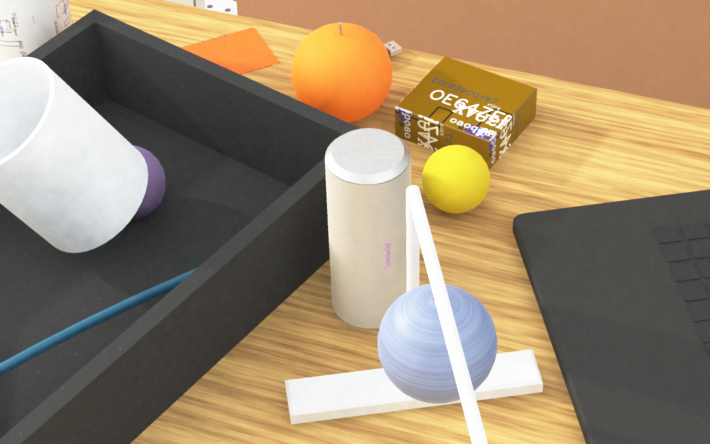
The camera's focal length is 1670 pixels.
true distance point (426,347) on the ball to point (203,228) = 0.321 meters
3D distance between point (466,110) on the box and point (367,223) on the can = 0.222 meters
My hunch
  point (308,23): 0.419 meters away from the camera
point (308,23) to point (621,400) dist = 0.885 meters
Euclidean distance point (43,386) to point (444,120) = 0.353 meters
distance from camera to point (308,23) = 1.83 meters
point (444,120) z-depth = 1.221 meters
